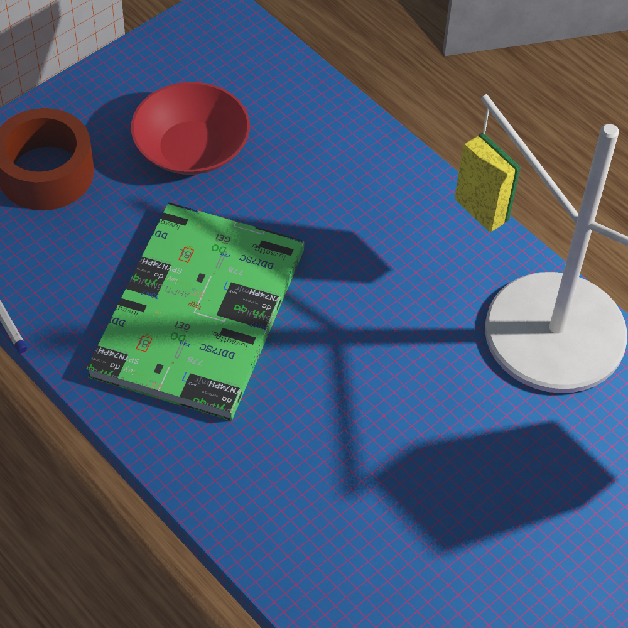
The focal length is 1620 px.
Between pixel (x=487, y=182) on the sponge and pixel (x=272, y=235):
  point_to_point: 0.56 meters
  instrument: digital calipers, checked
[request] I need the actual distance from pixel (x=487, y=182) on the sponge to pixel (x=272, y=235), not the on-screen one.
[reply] 0.56 meters
